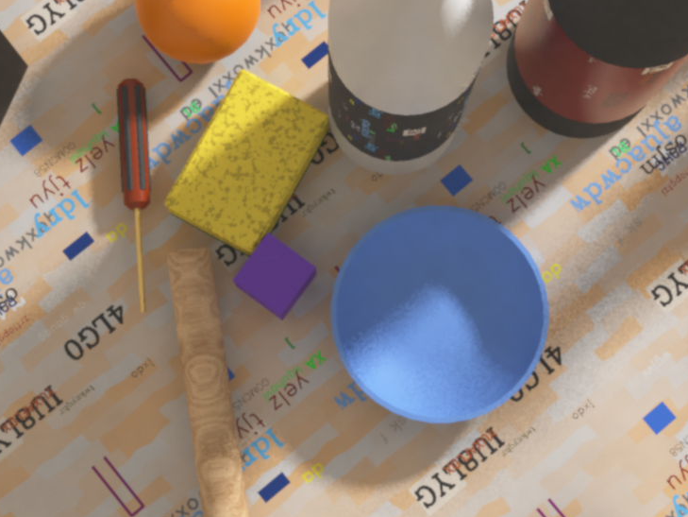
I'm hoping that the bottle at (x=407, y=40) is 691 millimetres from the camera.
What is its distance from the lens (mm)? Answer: 624 millimetres
